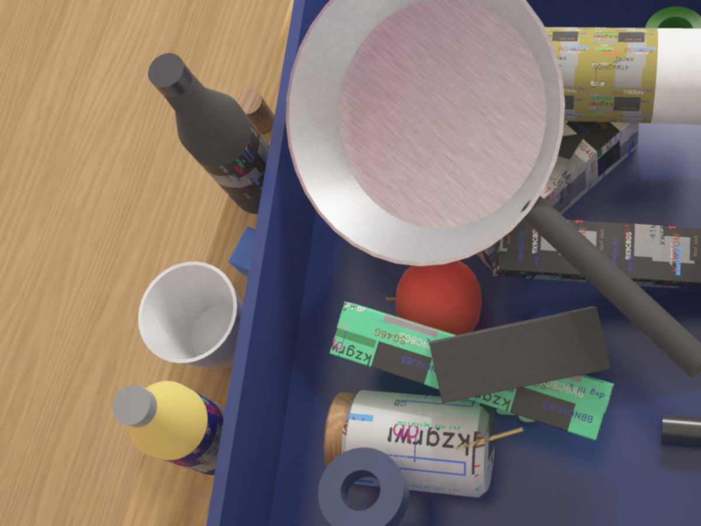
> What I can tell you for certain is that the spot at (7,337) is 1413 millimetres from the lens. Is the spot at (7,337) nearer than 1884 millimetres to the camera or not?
Yes.
